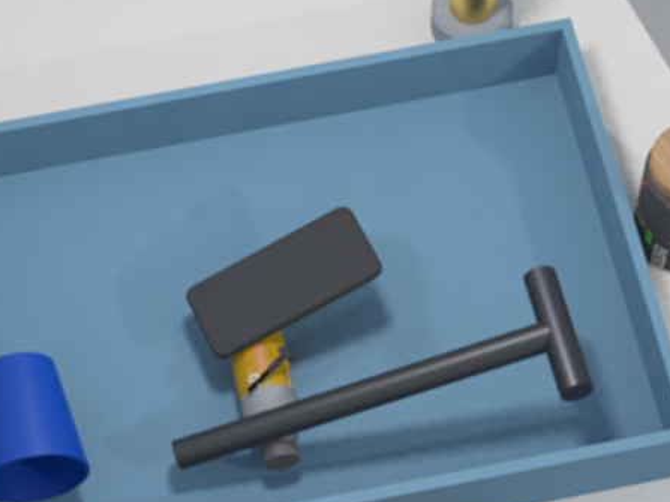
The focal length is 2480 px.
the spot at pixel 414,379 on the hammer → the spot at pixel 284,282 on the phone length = 0.14 m.
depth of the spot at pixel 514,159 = 2.14 m.
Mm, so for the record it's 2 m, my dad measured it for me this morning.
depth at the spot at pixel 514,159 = 2 m.
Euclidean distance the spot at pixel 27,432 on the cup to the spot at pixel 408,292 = 0.33 m.
